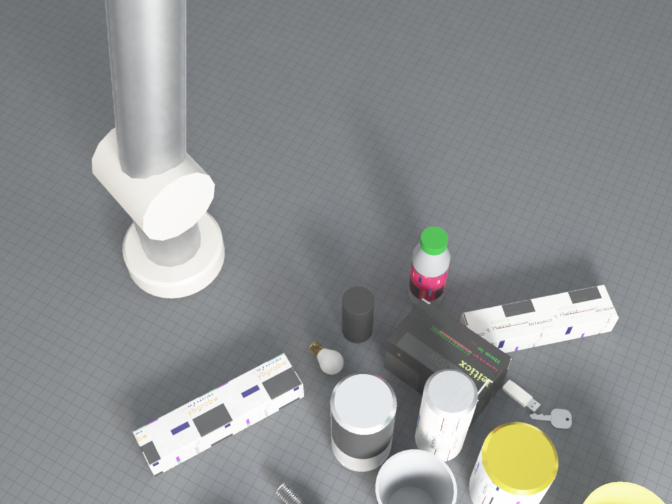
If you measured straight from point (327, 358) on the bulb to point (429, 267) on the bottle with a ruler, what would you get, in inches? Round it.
6 inches
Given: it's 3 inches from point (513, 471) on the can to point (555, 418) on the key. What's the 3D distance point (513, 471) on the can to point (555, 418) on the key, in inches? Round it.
3 inches
